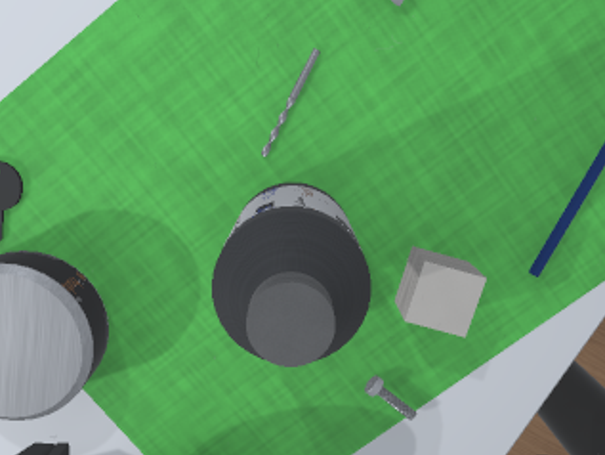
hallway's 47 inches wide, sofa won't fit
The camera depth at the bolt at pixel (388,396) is 13 inches.
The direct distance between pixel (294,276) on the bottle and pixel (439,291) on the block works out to 5 inches.
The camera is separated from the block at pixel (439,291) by 12 inches.
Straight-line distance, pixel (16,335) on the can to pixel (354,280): 7 inches.
